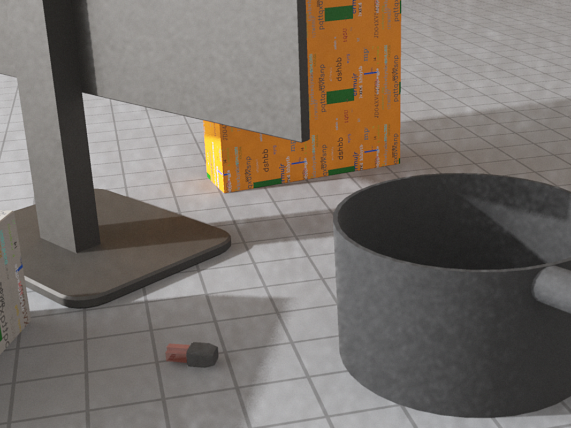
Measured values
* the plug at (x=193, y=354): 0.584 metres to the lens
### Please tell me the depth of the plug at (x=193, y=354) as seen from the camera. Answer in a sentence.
The stated value is 0.584 metres.

